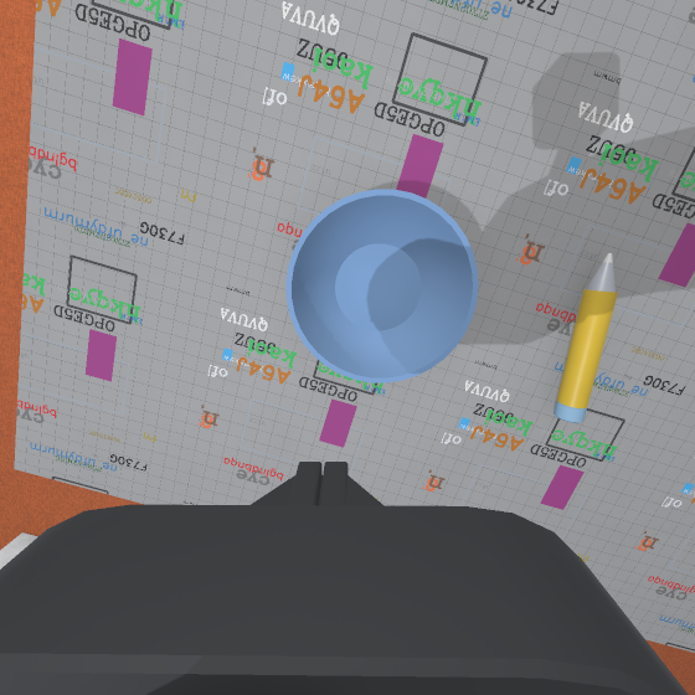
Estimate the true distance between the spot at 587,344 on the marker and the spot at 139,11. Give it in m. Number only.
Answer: 0.317
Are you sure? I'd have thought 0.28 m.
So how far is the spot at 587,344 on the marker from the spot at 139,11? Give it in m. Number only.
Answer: 0.317
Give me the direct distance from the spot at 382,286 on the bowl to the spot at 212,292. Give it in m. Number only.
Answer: 0.111
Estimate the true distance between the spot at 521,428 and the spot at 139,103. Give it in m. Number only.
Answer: 0.317
